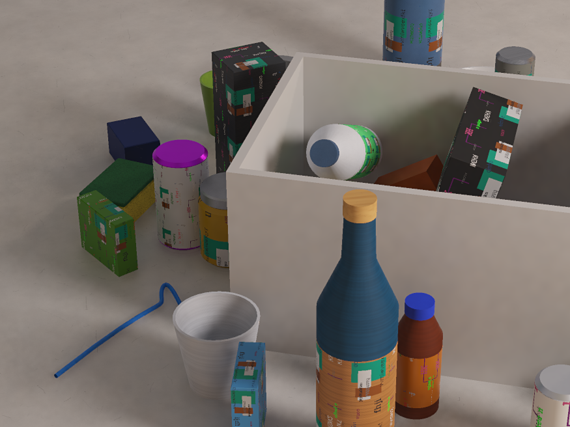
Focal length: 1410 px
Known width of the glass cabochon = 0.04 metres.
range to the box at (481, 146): 1.51 metres
